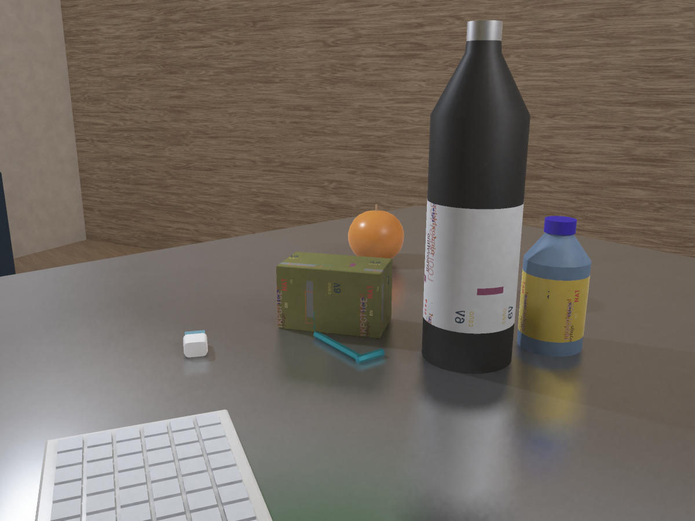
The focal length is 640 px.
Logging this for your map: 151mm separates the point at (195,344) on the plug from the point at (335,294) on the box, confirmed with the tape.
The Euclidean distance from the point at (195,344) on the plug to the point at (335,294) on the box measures 151mm.
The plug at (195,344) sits 620mm from the camera.
